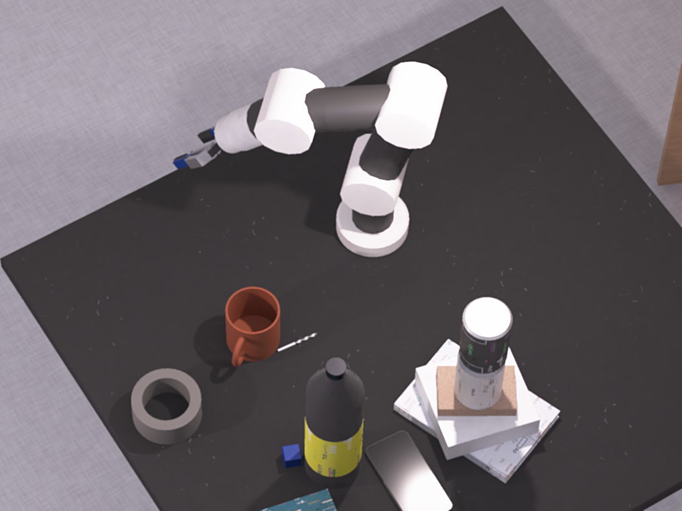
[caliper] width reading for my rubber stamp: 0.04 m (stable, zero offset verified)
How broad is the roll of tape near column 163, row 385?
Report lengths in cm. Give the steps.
Distance: about 429.8 cm
Edge pixels: (132, 406), (201, 406)
Apparent size = 201 - 132 = 69 px
Focal length: about 2750 px
Actual size = distance * apparent size / focal length = 429.8 * 69 / 2750 = 10.8 cm
